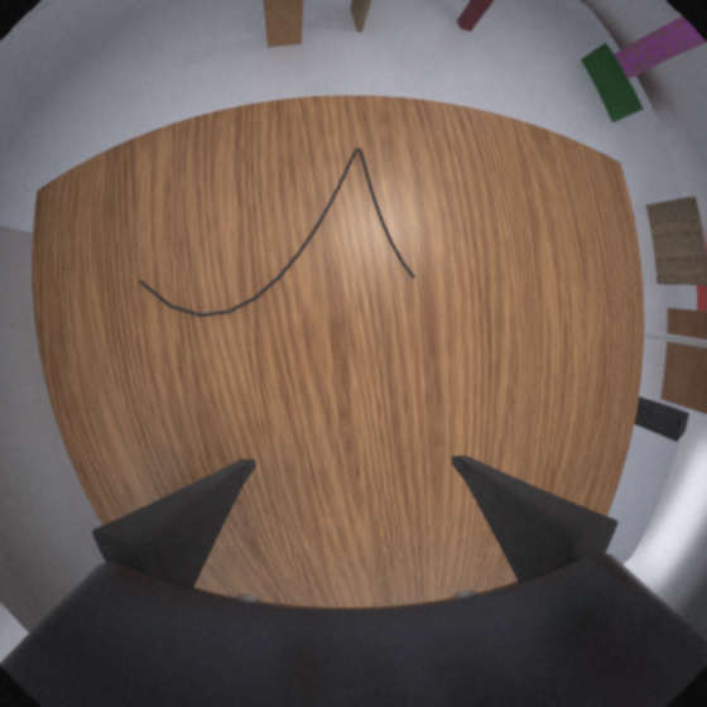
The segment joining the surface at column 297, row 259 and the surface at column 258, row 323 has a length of 7.1 centimeters.
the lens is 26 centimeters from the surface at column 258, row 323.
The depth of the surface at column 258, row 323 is 26 centimeters.
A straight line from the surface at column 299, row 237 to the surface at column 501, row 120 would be 31.3 centimeters long.
